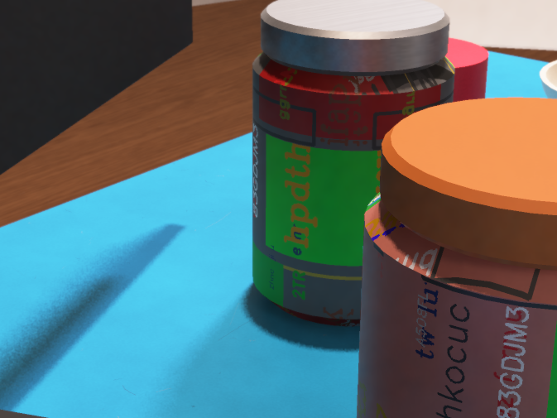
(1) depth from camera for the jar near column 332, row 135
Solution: 39.9 cm
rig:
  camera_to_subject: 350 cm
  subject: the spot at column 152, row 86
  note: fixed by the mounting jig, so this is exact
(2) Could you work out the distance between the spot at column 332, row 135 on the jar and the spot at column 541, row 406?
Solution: 17 cm
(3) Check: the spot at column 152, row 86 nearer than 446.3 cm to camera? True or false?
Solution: true
